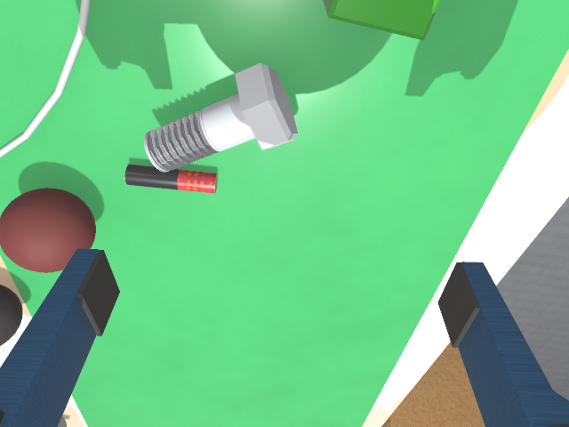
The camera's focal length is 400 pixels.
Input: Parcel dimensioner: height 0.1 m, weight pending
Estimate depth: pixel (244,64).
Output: approx. 0.169 m
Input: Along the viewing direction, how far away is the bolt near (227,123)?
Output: approx. 0.159 m
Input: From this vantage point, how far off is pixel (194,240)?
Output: approx. 0.235 m
